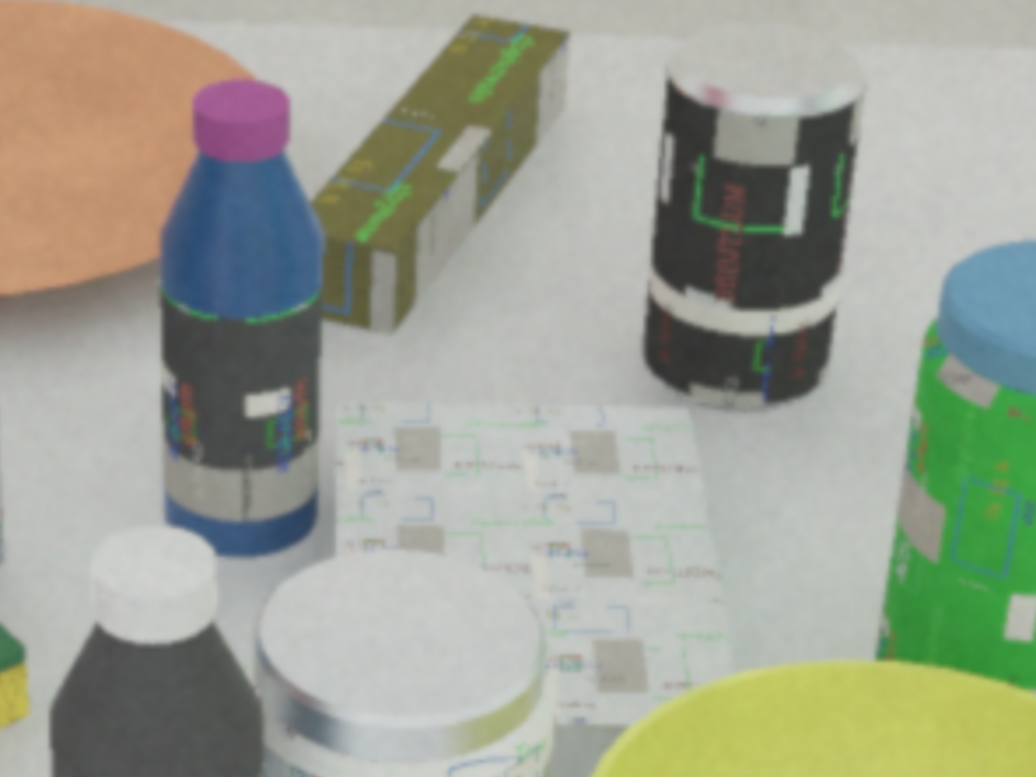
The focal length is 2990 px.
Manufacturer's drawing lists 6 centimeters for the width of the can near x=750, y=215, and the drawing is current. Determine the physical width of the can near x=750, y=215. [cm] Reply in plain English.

6cm wide.

